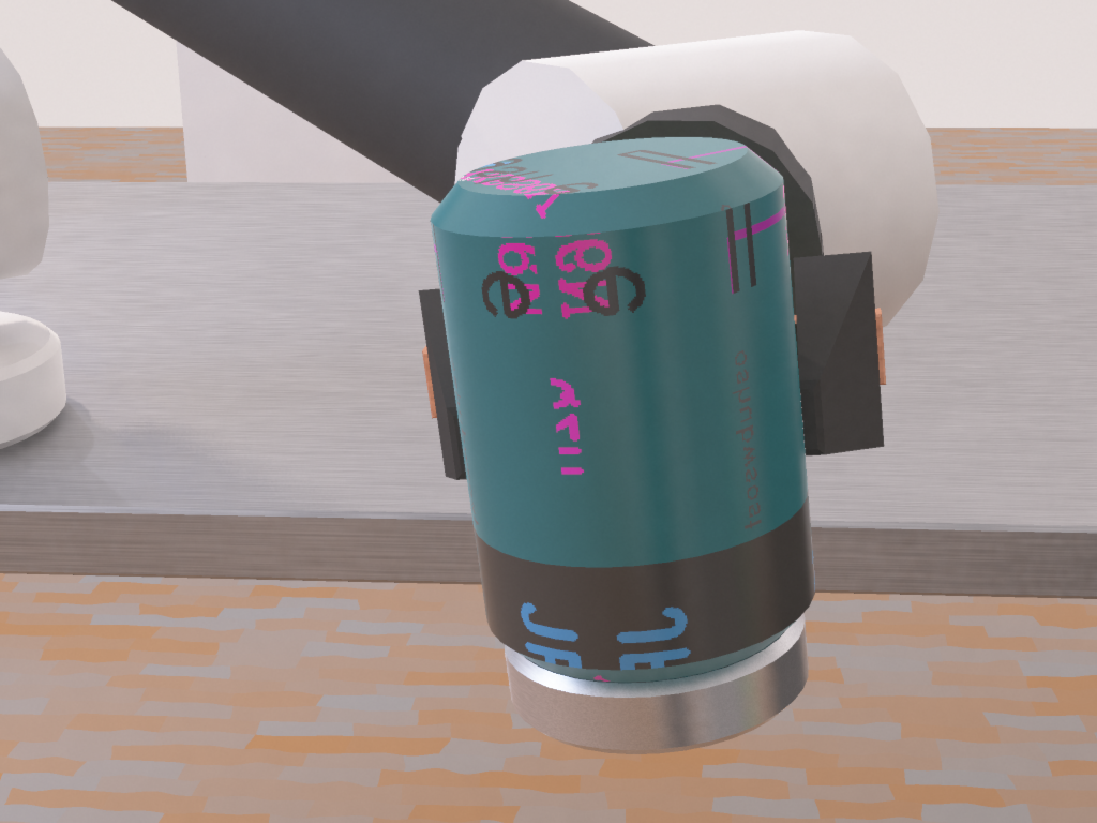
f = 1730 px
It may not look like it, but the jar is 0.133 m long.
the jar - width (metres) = 0.072
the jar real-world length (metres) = 0.133
